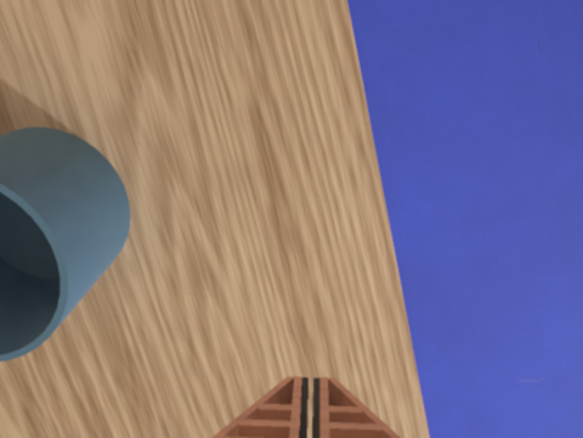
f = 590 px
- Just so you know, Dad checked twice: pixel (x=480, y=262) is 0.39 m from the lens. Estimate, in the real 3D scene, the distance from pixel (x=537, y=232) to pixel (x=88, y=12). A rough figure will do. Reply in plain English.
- Taking depth into account, pixel (x=537, y=232) and pixel (x=88, y=12) are 0.31 m apart.
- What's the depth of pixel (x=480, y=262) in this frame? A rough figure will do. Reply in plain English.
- Pixel (x=480, y=262) sits 0.39 m from the camera.
